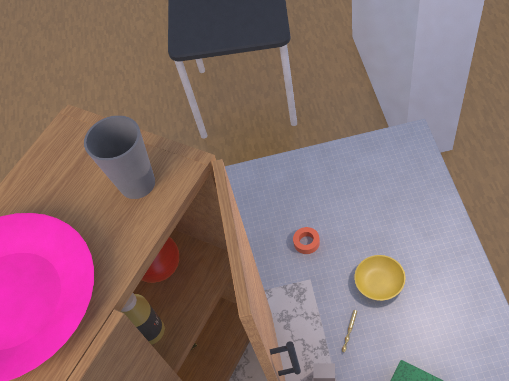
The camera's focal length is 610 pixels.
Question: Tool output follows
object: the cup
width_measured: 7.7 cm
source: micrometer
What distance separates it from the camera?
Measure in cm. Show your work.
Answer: True size: about 7.7 cm (given)
Opposite edges: (105, 172), (143, 140)
Size in the image = sqrt((143 - 105)^2 + (172 - 140)^2) = 50 px
Depth = focal length * true size / size in the image = 610 * 7.7 / 50 = 93.9 cm
